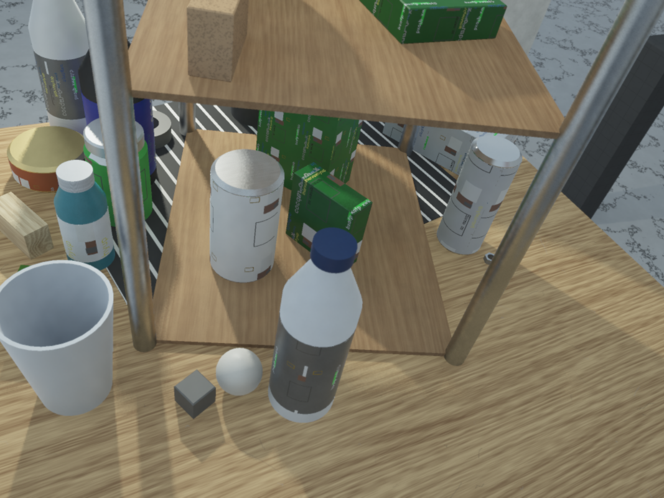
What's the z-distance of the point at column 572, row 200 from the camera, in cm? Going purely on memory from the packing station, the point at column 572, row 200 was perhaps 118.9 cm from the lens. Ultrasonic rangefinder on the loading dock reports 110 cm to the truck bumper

182.6

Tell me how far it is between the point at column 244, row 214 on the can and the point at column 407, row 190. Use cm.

28.1

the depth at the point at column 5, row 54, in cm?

206.4

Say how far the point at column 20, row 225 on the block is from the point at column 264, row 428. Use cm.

30.7

